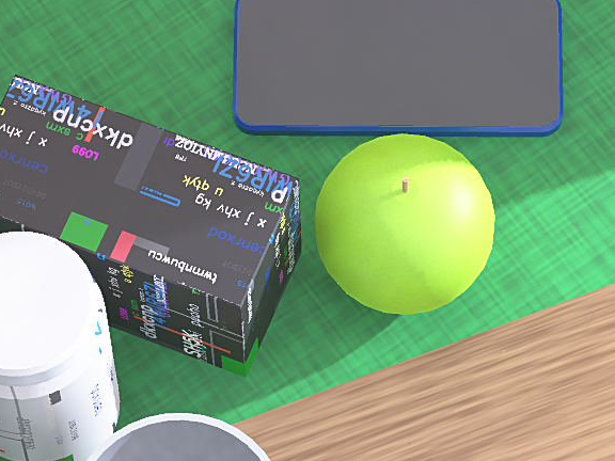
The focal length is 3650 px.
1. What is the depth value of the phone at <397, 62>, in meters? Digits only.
1.57
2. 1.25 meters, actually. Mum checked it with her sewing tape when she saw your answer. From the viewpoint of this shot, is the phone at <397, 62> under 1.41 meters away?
yes
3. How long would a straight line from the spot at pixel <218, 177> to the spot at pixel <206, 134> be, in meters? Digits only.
0.08
